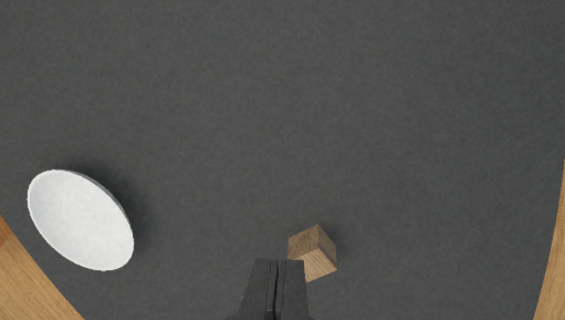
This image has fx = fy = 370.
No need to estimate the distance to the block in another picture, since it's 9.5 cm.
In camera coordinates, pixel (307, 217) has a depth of 31.2 cm.
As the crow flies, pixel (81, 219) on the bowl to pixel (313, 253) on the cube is 22.7 cm.
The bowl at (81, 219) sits 33.1 cm from the camera.
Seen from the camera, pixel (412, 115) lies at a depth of 25.9 cm.
